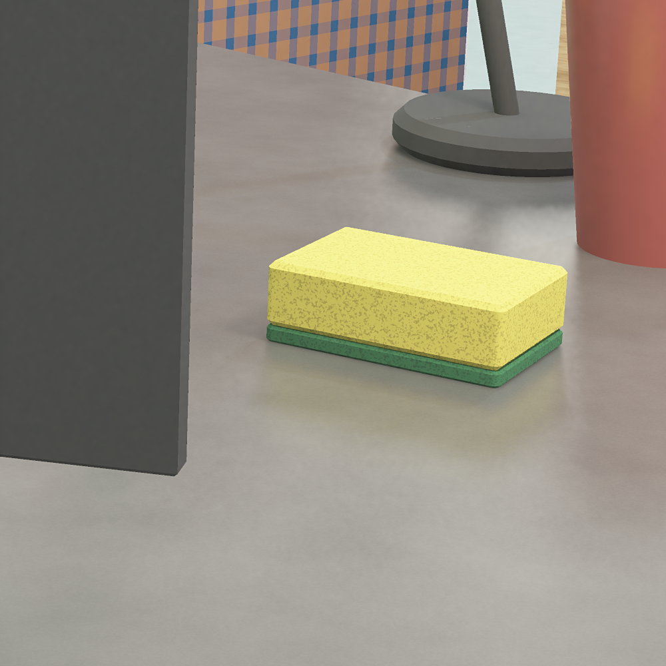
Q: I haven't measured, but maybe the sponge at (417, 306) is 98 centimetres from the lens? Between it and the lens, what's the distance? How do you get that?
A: Real size ≈ 10.7 cm
Edges: (268, 279), (562, 333)
Size in pixels = sqrt((562 - 268)^2 + (333 - 279)^2) = 299 px
Focal length ≈ 2330 px
Distance = focal length * real size / size in pixels = 2330 * 10.7 / 299 = 83.4 cm
